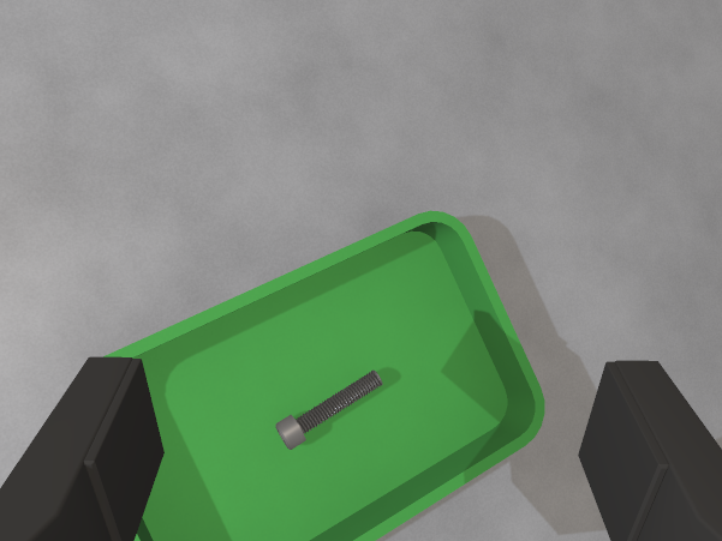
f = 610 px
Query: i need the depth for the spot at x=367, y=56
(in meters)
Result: 0.218
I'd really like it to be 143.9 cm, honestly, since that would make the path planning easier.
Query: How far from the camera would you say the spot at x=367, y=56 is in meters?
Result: 0.218
